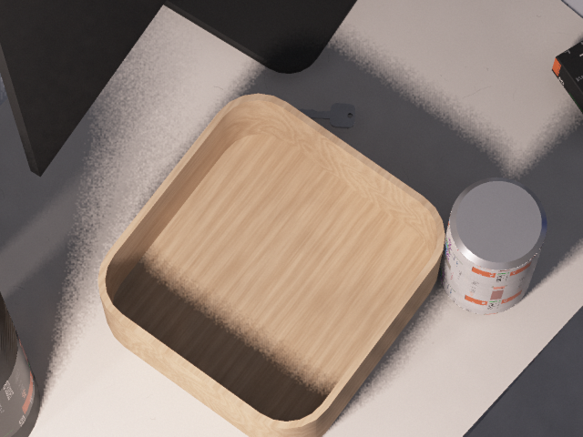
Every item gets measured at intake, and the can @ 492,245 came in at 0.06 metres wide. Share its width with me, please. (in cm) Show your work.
Physical span ≈ 6.0 cm, as given
There's nothing to calculate: the width is 6.0 cm.
